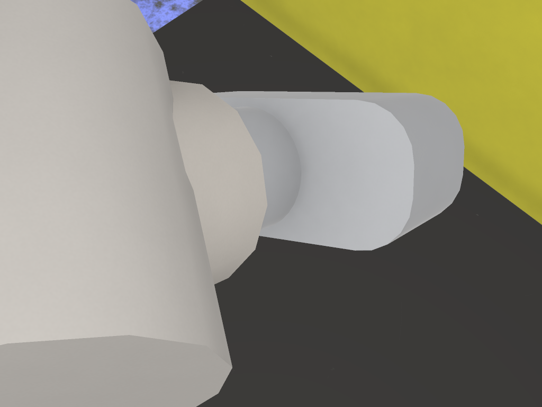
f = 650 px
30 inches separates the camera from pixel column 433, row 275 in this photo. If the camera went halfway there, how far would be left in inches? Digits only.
15
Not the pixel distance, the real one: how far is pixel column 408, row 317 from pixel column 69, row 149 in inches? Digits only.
25.3
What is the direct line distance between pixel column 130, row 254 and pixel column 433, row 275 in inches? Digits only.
26.3
